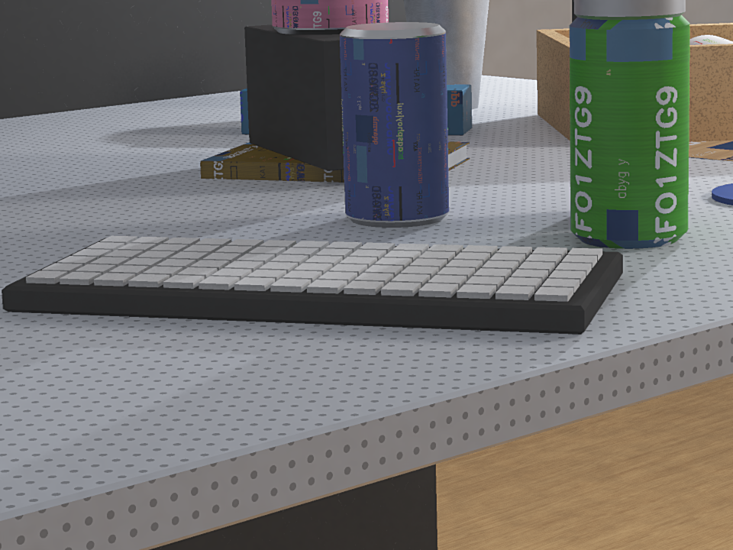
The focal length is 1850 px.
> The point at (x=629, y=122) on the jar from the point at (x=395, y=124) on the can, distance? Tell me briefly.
Close to 0.158 m.
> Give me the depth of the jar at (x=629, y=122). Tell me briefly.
The camera is 1.045 m from the jar at (x=629, y=122).
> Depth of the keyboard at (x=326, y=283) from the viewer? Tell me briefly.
I'd say 0.921 m.
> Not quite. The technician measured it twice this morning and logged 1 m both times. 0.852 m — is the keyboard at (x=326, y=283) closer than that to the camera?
No
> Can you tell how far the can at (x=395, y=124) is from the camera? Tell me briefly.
That's 1.23 m.
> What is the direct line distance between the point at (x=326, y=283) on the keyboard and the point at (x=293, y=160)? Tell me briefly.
0.474 m
